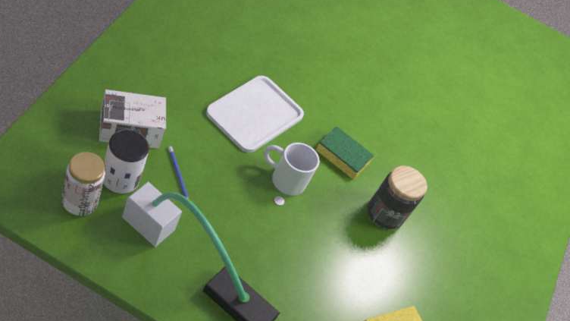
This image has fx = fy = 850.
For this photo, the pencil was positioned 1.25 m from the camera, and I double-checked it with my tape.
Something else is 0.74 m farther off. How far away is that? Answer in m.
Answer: 1.99 m
